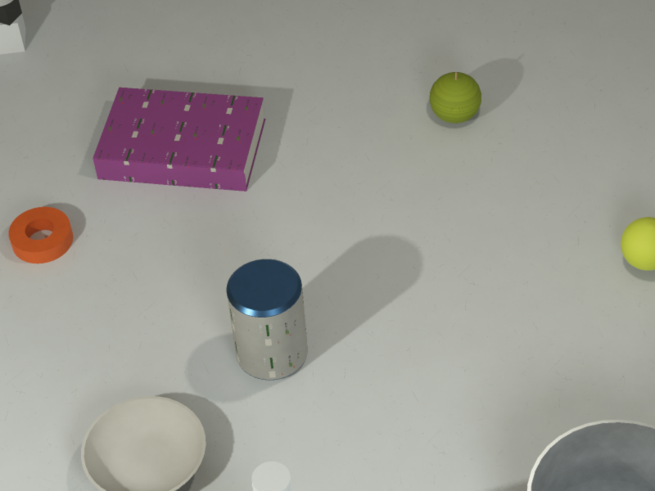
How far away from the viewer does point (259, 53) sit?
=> 1.8 m
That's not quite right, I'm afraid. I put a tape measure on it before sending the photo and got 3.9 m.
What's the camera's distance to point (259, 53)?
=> 3.9 m
